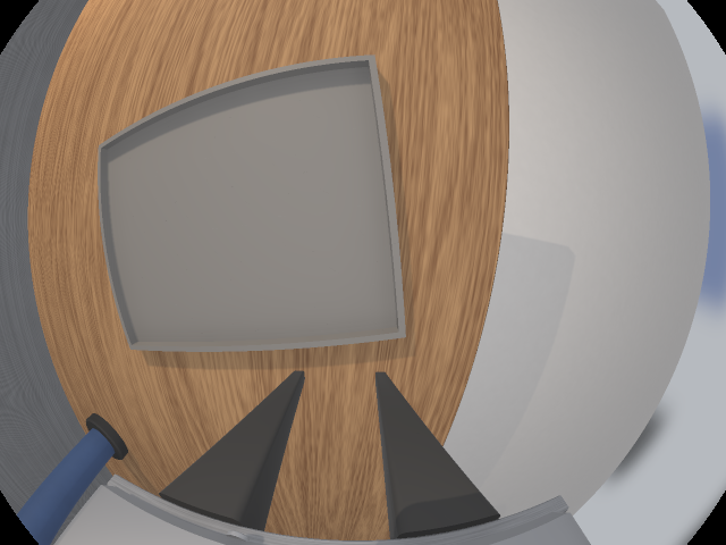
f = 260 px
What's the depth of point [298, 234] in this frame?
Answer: 0.175 meters
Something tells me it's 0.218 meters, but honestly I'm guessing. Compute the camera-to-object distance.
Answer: 0.175 meters
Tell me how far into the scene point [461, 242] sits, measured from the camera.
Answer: 0.183 meters
